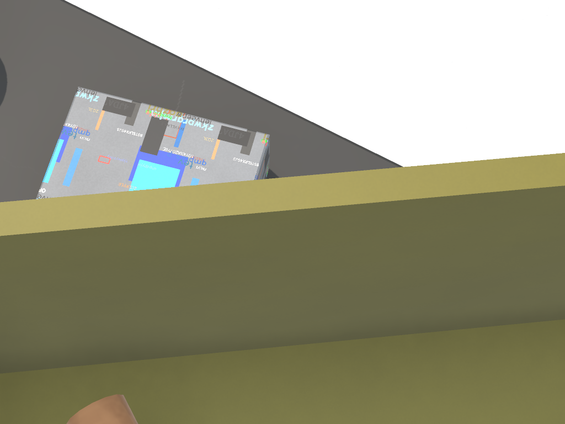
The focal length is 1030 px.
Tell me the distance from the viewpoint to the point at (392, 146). Approximately 1.38 m
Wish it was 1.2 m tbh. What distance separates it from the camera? Approximately 1.38 m
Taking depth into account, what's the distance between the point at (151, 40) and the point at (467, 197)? Approximately 1.19 m
